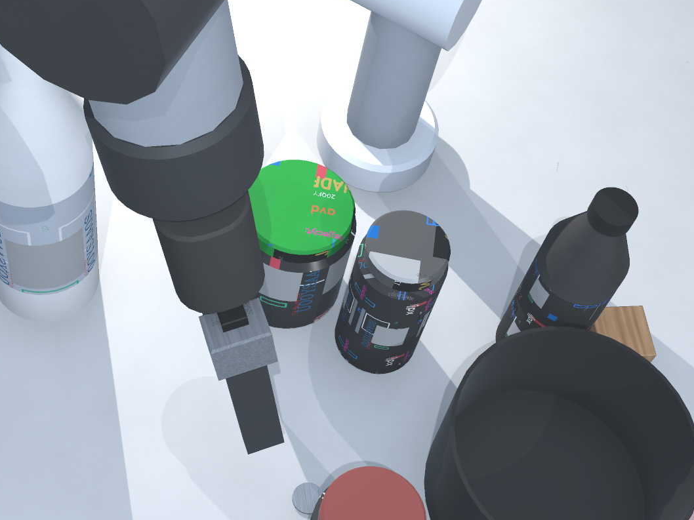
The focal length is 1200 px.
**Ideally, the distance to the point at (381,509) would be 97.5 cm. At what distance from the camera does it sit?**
~72.4 cm.

